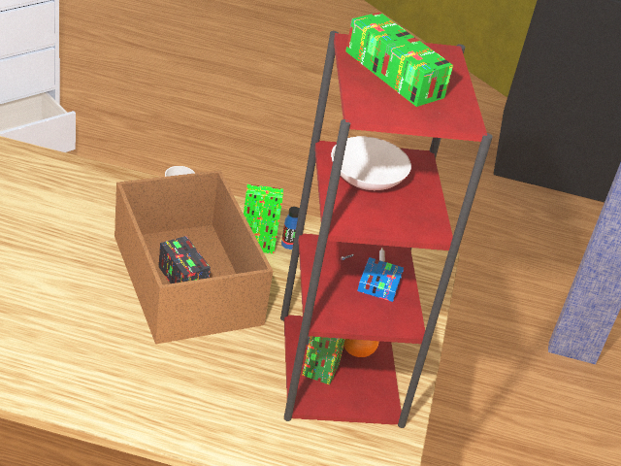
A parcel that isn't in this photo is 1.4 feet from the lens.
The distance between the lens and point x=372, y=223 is 6.7 feet.
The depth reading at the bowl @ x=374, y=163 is 7.1 feet.
